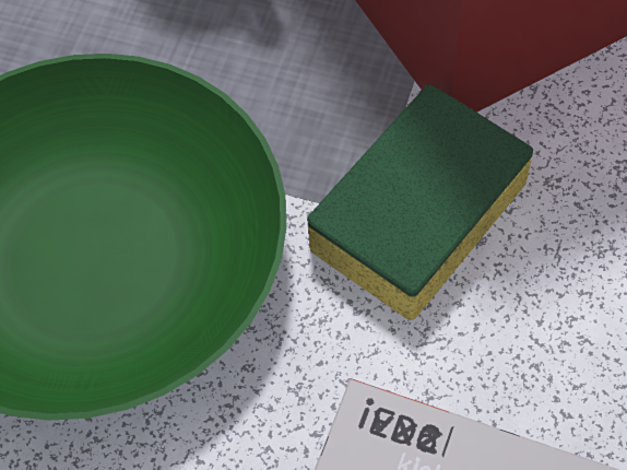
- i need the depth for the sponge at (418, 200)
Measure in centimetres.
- approx. 60.7 cm
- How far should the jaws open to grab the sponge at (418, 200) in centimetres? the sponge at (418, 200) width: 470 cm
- Roughly 6.9 cm. The 470 cm figure must have the wrong number or unit.
